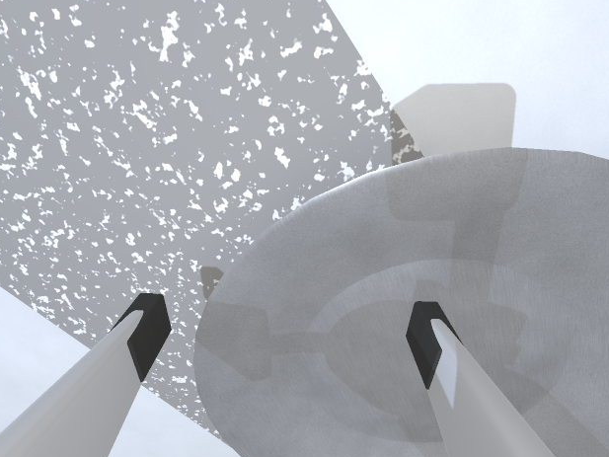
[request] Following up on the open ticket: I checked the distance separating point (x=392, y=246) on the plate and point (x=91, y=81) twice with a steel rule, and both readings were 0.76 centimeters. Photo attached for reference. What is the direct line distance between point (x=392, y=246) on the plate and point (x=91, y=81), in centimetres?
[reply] I think there's been a mix-up: it looks like 14.1 centimeters, not 0.76 centimeters.
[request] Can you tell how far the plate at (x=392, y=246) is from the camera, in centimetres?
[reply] Depth: 12.7 centimeters.
